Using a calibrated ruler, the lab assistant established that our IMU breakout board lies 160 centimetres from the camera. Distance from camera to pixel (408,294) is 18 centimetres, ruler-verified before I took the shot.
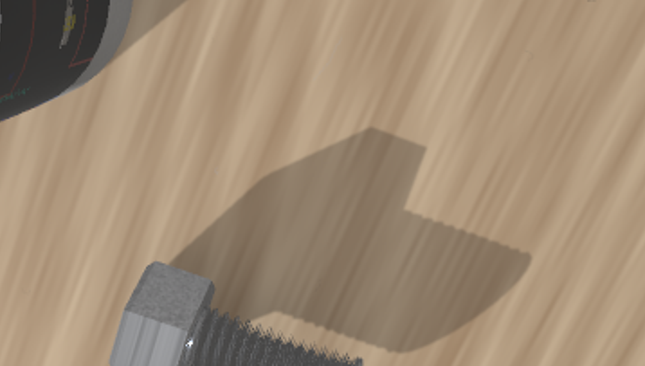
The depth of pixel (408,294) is 18 centimetres.
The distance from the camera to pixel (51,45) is 14 centimetres.
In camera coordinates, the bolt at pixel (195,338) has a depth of 17 centimetres.
